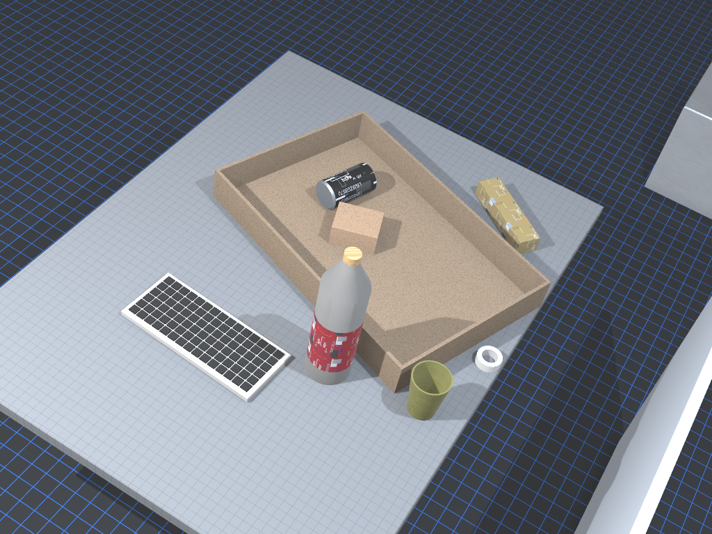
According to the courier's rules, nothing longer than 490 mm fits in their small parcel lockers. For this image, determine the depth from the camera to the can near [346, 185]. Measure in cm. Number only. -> 214
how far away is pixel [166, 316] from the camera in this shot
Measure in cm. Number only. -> 189
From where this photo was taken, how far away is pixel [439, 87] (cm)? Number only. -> 372
